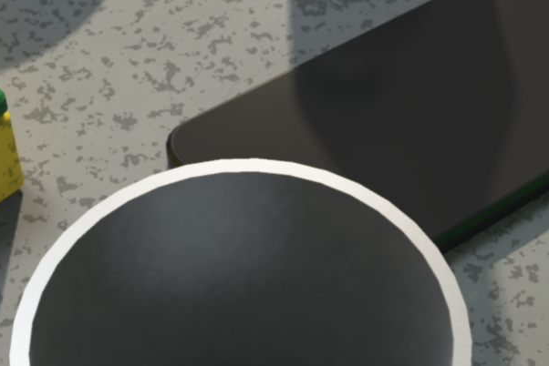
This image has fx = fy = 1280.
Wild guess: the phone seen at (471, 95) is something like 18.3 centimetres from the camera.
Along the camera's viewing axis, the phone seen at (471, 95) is 35.5 centimetres out.
